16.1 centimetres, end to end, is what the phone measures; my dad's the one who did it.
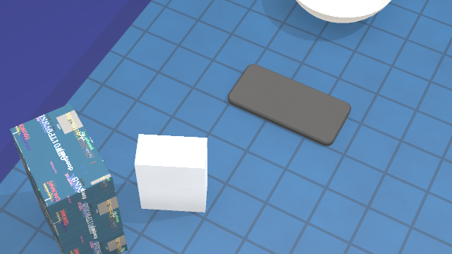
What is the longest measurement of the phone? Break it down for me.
Physical size ≈ 16.1 cm (your figure)
So the length is 16.1 cm.
